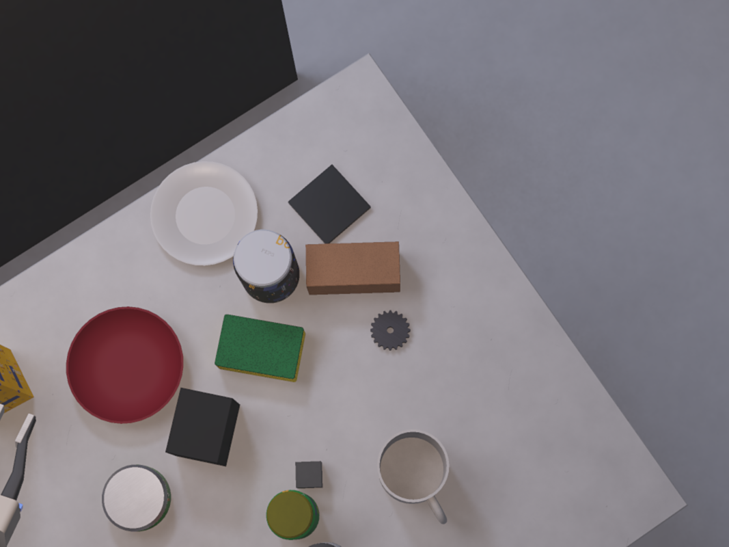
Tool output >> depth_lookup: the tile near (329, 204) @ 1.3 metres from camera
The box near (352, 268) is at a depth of 1.2 metres.
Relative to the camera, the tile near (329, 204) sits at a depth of 1.3 metres.
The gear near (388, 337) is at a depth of 1.3 metres.
